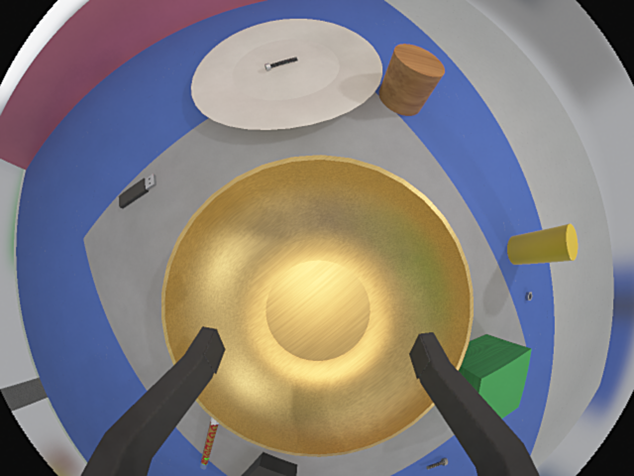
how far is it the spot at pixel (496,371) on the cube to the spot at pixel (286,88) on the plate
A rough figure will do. 12 in
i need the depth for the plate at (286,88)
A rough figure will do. 7 in
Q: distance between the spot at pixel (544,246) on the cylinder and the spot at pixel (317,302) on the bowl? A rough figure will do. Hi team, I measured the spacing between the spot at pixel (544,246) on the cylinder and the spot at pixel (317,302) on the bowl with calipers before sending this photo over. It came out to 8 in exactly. 8 in
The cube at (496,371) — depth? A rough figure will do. 4 in
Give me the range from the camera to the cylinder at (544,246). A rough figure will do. 5 in
